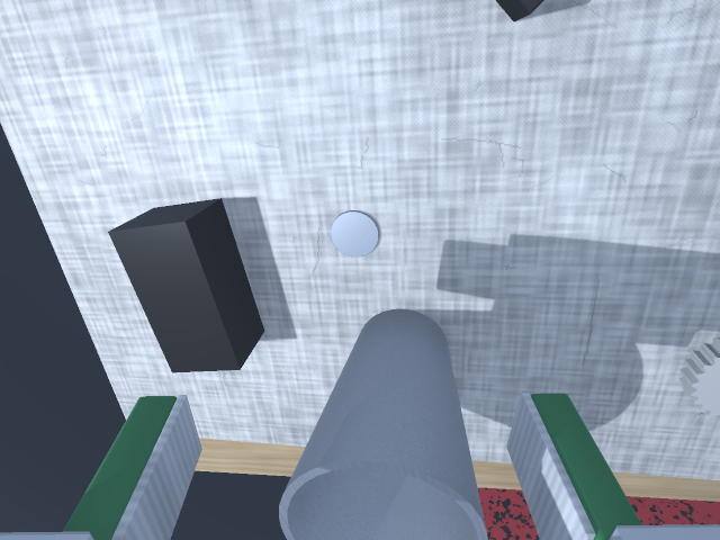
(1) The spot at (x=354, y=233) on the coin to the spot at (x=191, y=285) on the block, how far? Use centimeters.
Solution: 7.9
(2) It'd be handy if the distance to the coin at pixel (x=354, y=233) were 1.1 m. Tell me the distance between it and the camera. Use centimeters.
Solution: 20.4
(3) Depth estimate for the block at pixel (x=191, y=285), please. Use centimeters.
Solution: 19.3
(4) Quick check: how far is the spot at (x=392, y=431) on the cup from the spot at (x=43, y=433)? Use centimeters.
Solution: 210.9
